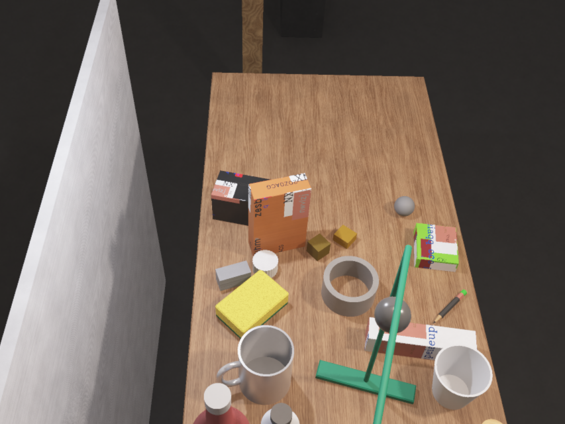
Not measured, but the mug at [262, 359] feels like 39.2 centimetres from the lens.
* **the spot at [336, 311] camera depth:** 113.2 centimetres
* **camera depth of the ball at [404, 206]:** 125.4 centimetres
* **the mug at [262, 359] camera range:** 107.1 centimetres
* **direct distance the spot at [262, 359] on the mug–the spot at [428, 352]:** 27.3 centimetres
